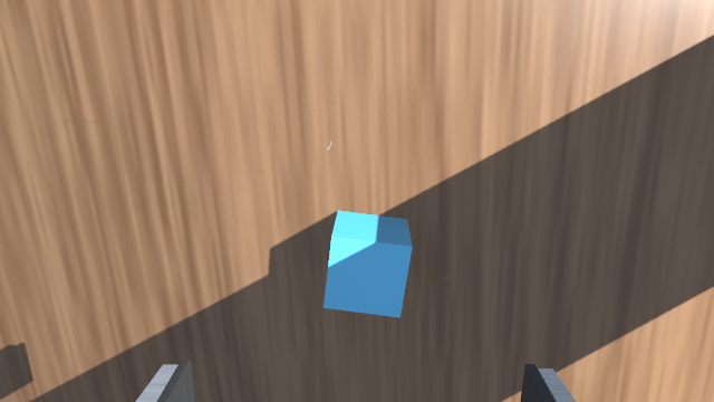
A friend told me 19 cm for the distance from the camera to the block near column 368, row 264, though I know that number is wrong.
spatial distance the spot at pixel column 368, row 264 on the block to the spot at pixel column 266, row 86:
7 cm.
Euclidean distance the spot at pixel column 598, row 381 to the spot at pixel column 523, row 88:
12 cm.
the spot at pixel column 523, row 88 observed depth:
16 cm.
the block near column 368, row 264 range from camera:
15 cm.
